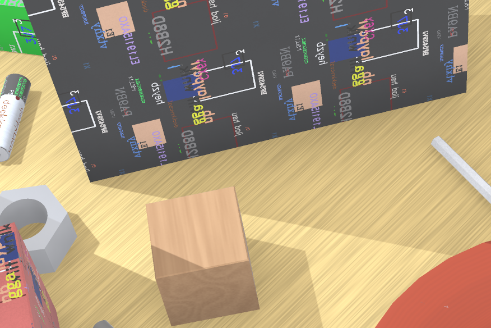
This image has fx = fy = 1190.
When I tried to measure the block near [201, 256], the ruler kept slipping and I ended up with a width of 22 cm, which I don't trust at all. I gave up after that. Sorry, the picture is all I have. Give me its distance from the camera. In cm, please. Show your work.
Physical size ≈ 4.2 cm
Endpoints: (153, 266), (247, 247)
Size in pixels = √((247 - 153)² + (266 - 247)²) = 96 px
Depth = focal length × physical size / size in pixels = 1190 × 4.2 / 96 = 52.1 cm
